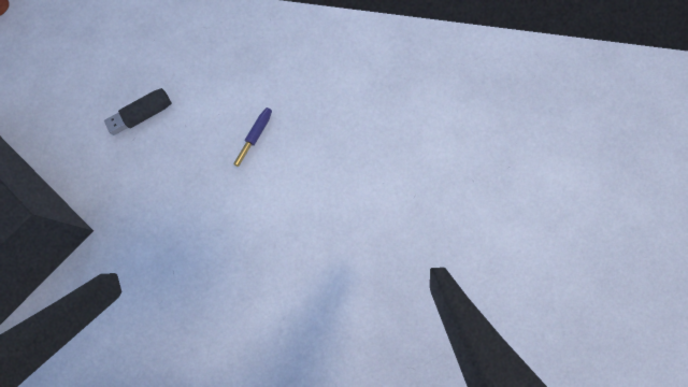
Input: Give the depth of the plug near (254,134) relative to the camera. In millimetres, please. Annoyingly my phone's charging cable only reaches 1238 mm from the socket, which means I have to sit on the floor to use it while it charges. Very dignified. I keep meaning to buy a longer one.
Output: The depth is 221 mm.
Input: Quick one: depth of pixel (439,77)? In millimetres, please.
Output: About 232 mm.
